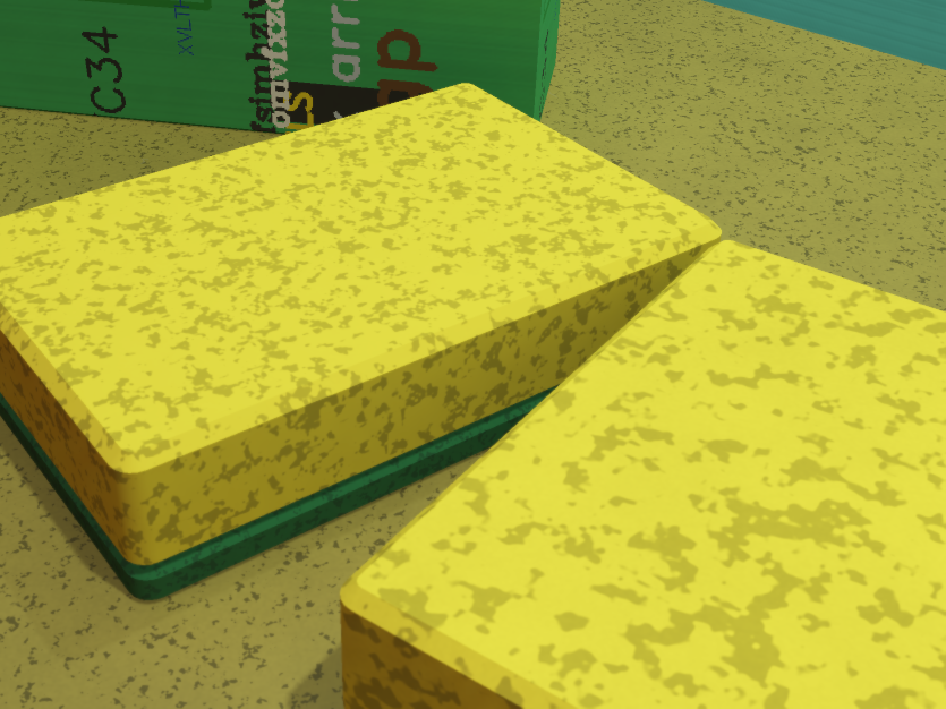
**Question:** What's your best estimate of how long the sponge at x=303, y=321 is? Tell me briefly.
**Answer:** The span of the sponge at x=303, y=321 along its longest direction is 11.6 centimeters.

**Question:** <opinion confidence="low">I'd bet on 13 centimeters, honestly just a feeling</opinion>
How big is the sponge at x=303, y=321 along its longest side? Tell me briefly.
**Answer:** Along its longest axis, the sponge at x=303, y=321 measures 11.6 centimeters.

